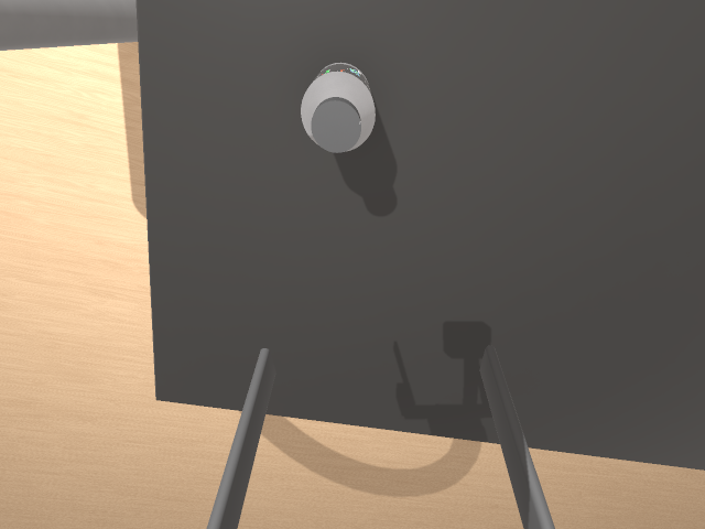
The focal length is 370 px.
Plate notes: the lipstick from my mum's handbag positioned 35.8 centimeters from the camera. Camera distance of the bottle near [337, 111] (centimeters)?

21.6 centimeters

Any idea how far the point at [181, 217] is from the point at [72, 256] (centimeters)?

99.2 centimeters

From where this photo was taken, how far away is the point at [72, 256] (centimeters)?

114.2 centimeters

